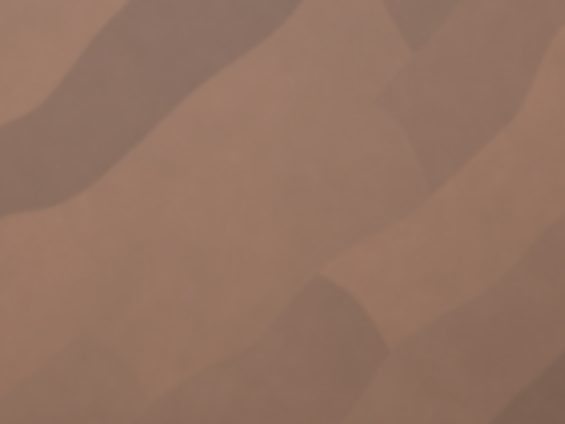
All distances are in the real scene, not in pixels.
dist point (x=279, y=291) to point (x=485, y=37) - 2 inches
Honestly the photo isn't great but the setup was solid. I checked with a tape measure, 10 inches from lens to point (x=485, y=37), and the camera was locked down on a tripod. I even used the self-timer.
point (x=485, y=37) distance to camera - 10 inches
